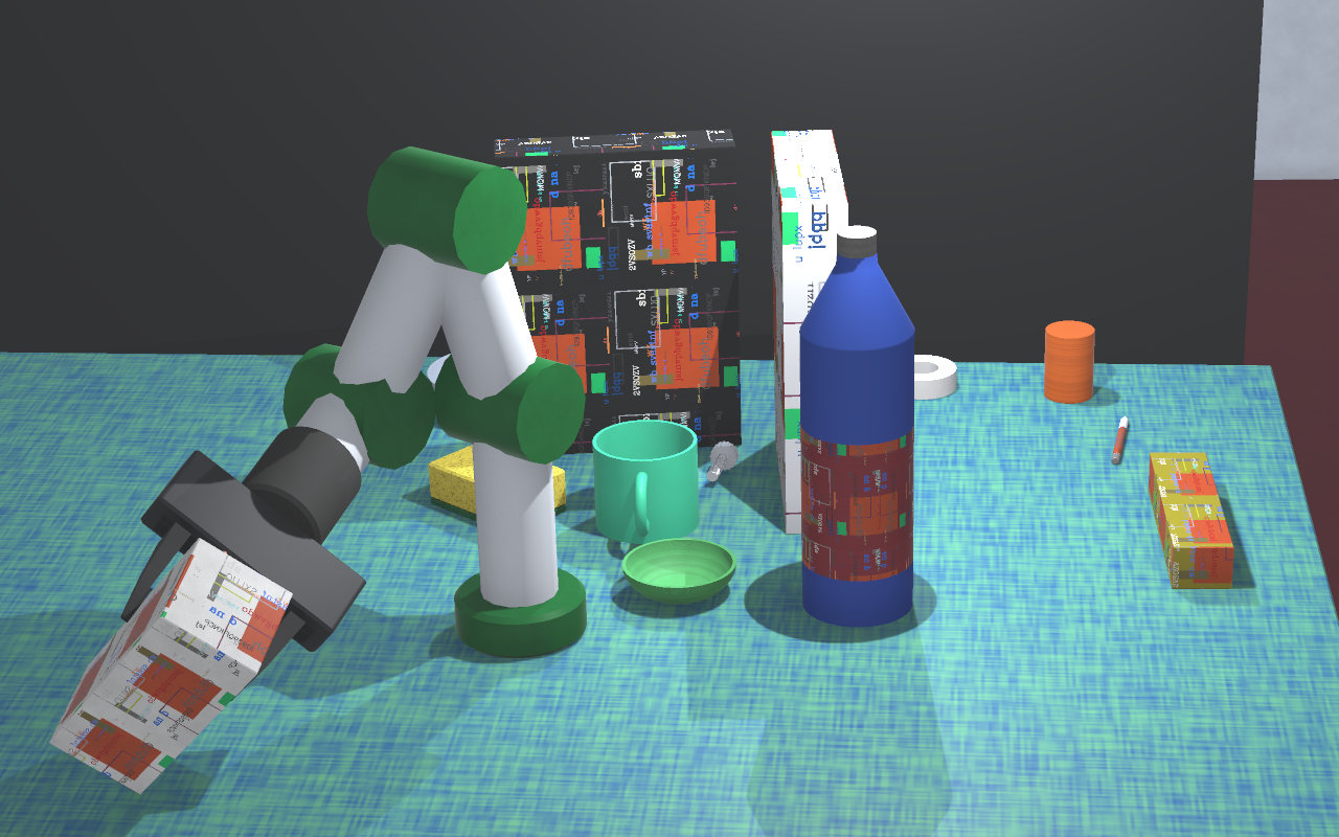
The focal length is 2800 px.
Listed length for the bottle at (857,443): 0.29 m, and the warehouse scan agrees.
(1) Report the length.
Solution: 0.29 m
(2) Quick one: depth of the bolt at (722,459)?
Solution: 2.24 m
